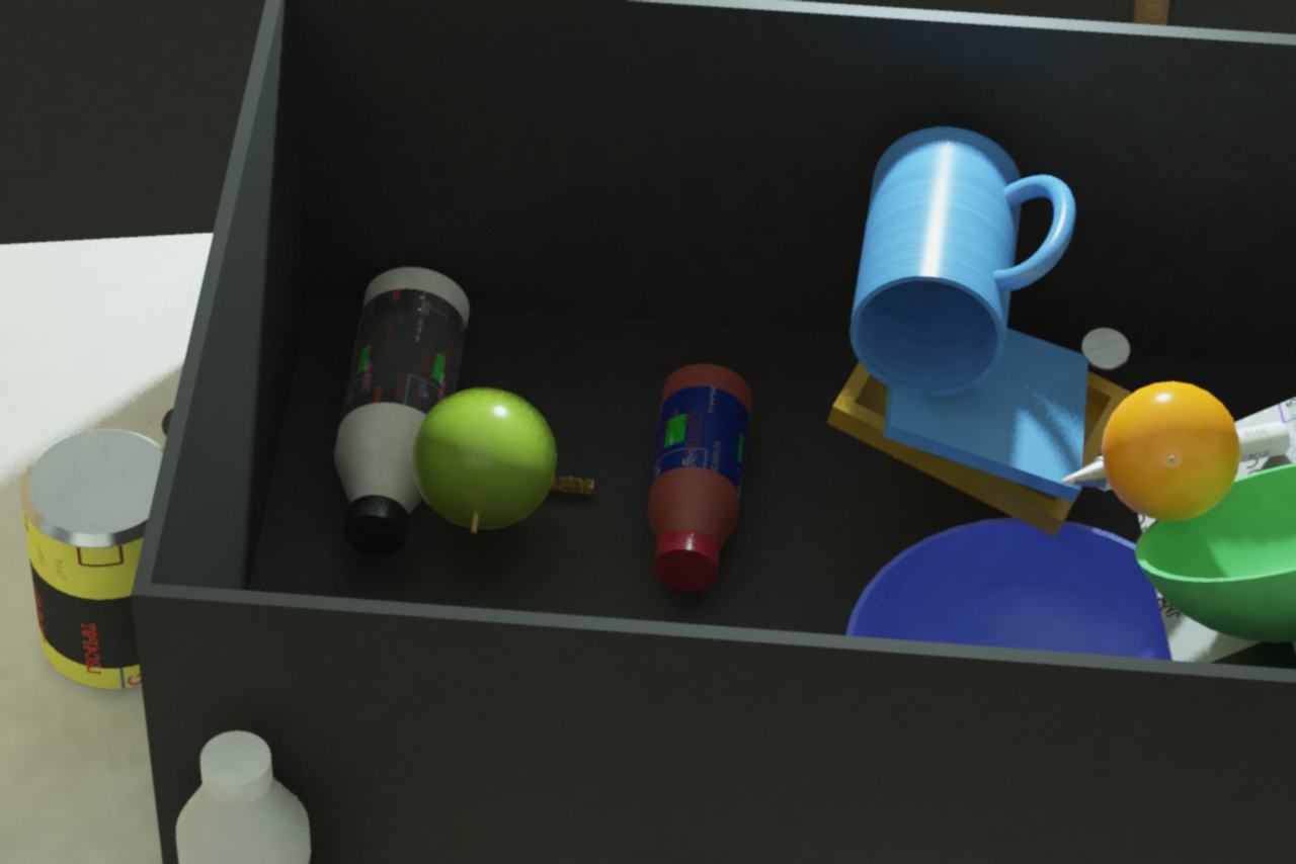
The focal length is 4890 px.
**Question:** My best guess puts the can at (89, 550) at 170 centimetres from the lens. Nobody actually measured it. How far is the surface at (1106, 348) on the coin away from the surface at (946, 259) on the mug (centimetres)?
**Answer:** 14 centimetres

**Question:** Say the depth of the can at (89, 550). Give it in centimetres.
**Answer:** 224 centimetres

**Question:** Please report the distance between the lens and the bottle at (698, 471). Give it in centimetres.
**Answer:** 235 centimetres

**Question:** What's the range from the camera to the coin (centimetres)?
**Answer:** 235 centimetres

